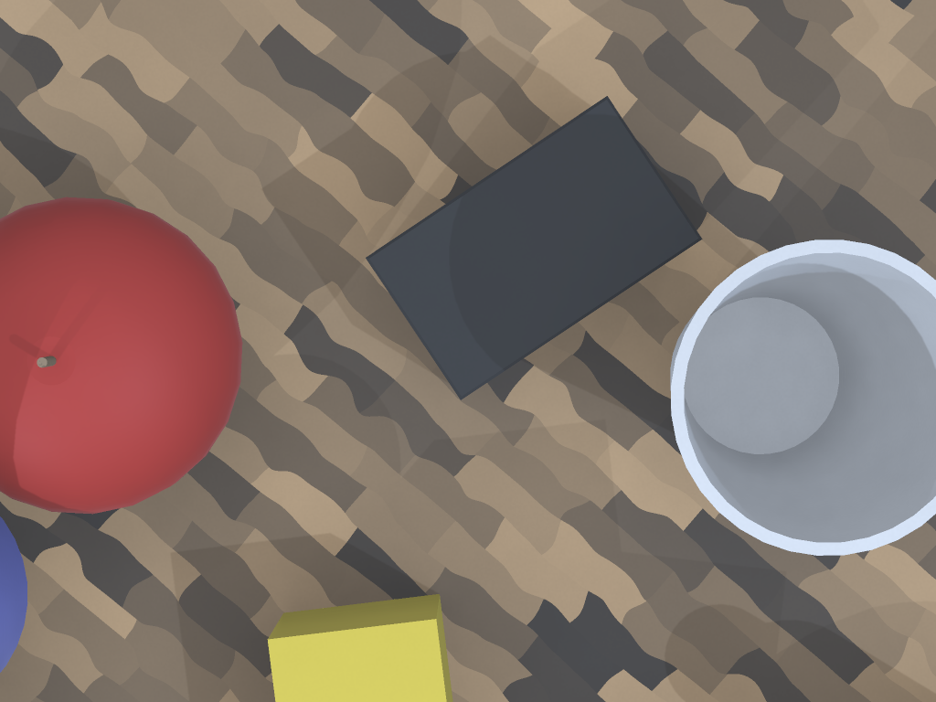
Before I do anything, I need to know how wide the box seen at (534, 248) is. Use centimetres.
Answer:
4.5
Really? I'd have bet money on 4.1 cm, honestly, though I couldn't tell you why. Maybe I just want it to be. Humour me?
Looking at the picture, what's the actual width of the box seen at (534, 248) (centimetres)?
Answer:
4.5
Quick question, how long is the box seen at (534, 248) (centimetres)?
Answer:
7.6
